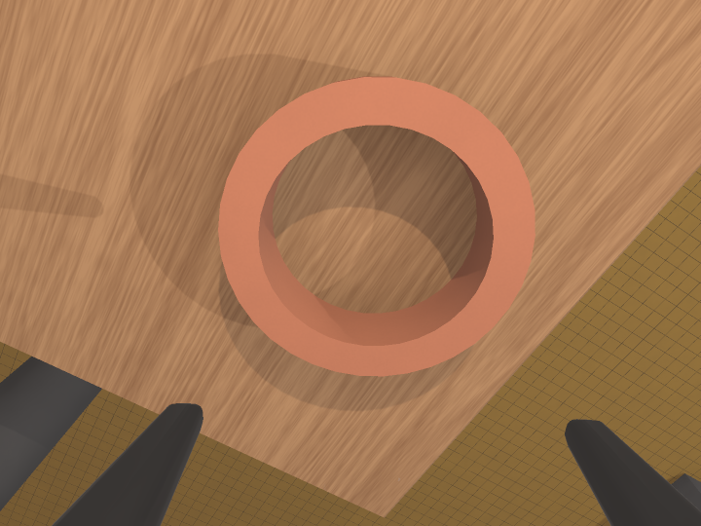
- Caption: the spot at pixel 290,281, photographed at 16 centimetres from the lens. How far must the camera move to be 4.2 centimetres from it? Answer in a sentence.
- That comes to 11.8 centimetres.
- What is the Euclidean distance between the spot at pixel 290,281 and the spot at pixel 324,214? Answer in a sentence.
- Between the spot at pixel 290,281 and the spot at pixel 324,214, the distance is 2.6 centimetres.
